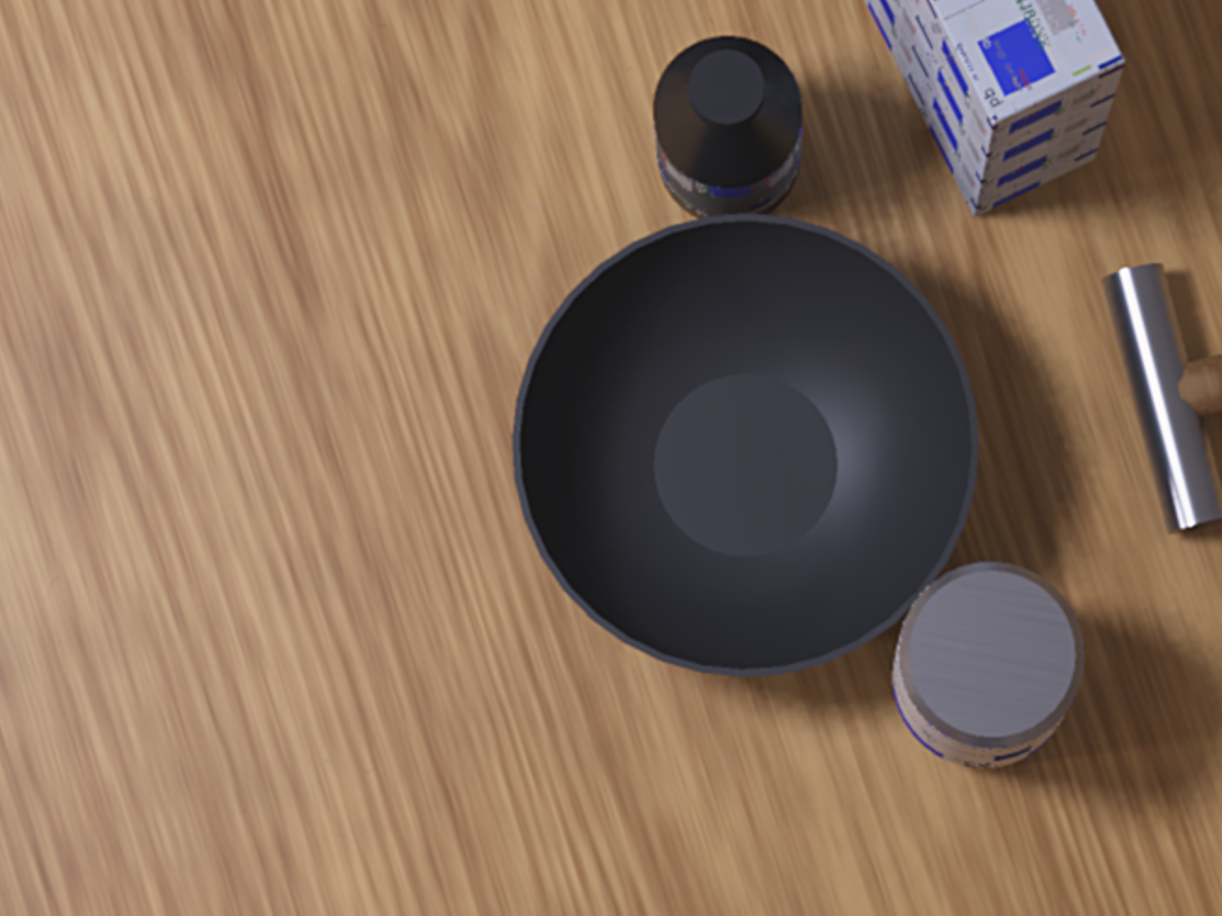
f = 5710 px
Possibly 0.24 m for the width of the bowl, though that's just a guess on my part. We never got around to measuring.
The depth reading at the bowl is 2.38 m.
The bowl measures 0.19 m across.
